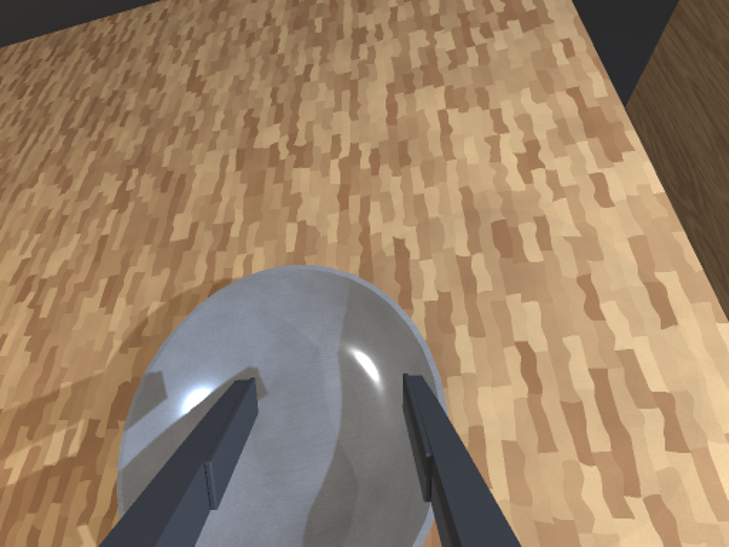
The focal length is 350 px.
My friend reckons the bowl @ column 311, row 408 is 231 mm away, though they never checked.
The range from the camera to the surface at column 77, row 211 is 362 mm.
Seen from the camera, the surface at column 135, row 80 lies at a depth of 452 mm.
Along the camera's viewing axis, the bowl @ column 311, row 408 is 220 mm out.
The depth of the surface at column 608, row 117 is 269 mm.
